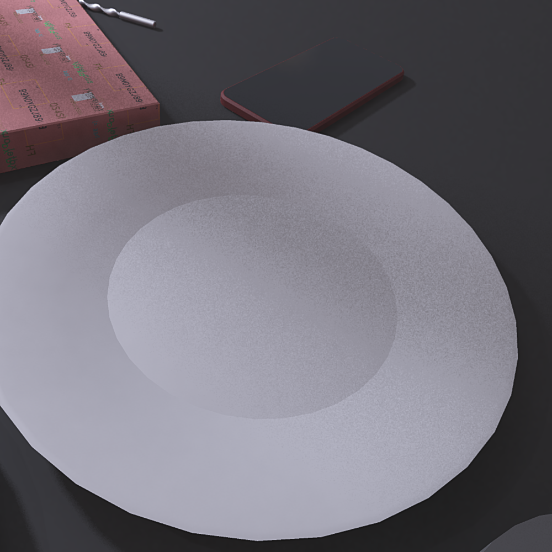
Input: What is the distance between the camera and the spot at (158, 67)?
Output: about 0.426 m
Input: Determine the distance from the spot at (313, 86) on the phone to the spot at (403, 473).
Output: about 0.297 m
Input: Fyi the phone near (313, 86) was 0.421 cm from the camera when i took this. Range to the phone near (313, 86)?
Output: Roughly 0.421 m. The 0.421 cm figure must have the wrong number or unit.
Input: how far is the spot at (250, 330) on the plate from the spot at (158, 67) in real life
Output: about 0.252 m
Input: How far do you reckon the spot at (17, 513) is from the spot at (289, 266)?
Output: about 0.165 m
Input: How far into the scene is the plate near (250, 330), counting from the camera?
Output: about 0.268 m
